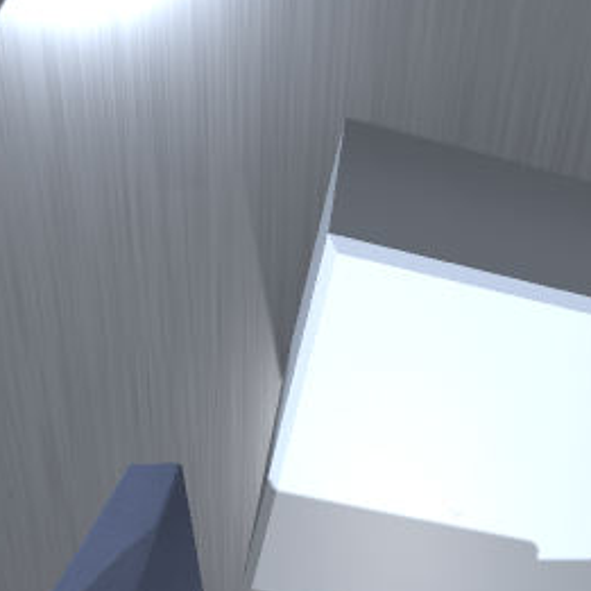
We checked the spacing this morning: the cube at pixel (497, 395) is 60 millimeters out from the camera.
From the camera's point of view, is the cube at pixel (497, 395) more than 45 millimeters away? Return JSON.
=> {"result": true}
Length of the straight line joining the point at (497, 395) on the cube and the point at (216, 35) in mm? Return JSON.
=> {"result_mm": 50}
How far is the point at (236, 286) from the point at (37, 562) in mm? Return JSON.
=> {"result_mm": 59}
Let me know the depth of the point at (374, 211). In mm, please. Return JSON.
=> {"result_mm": 63}
